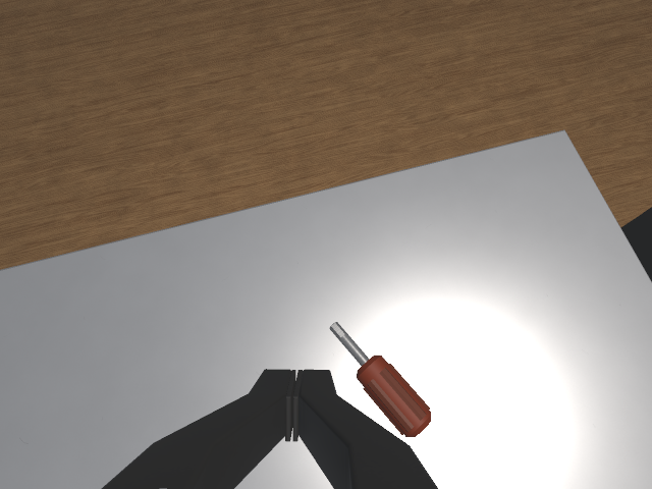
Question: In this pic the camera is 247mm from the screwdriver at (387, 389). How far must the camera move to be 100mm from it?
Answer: 147mm

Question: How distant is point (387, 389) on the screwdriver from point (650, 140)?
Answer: 1390mm

